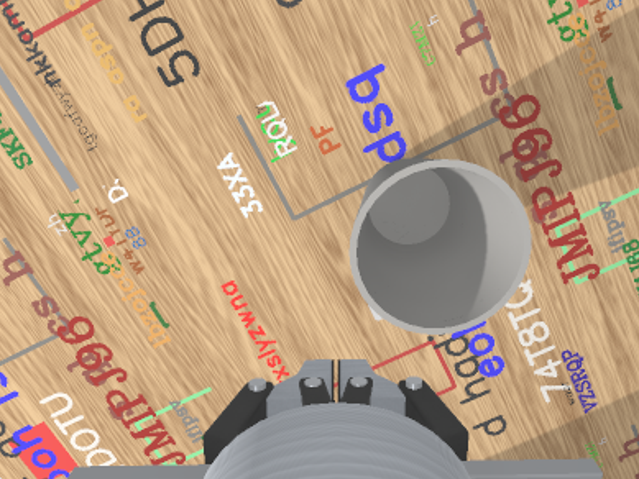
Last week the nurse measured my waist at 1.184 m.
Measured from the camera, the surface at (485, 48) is 0.298 m away.
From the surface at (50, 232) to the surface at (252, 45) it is 0.158 m.
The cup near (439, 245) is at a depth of 0.307 m.
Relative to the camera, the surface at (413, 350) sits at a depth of 0.345 m.
